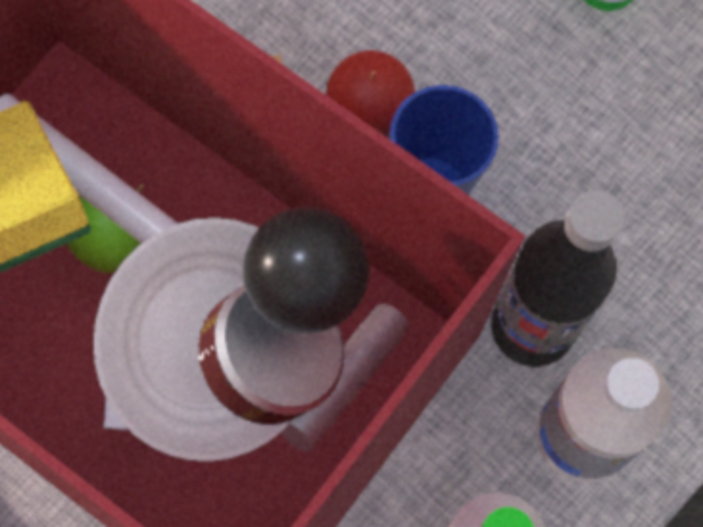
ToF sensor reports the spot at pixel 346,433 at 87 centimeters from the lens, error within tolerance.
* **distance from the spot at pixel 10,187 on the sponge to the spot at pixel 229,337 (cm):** 14
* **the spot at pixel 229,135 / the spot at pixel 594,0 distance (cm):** 25
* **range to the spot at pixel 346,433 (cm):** 87
